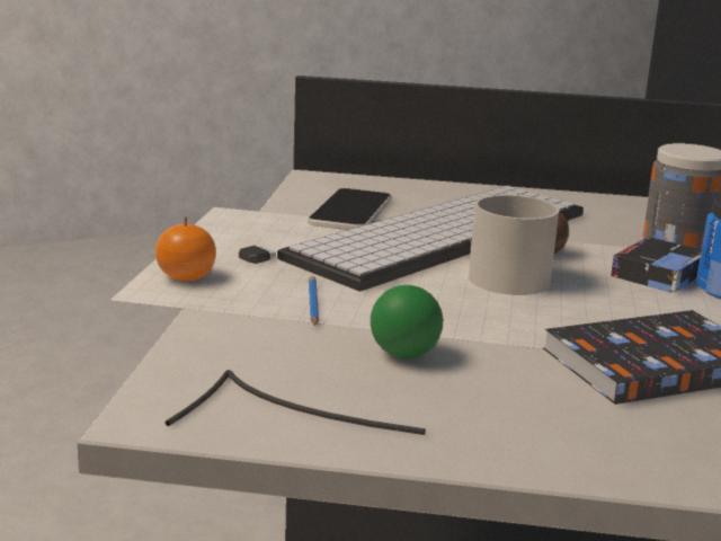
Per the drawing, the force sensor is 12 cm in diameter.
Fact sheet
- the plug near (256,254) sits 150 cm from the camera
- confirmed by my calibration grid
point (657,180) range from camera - 162 cm
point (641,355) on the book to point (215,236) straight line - 72 cm
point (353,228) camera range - 167 cm
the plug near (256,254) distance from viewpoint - 150 cm
